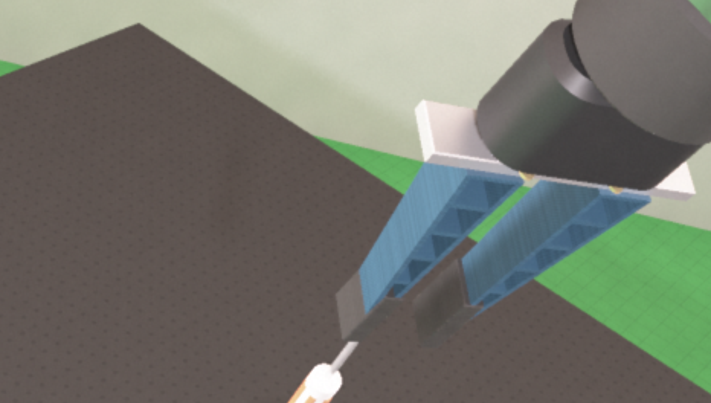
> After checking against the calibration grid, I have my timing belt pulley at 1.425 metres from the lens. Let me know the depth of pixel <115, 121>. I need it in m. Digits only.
1.255
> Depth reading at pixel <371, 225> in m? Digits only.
1.216
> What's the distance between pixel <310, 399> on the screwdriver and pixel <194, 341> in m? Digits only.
0.487
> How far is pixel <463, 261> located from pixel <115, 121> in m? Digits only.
0.776
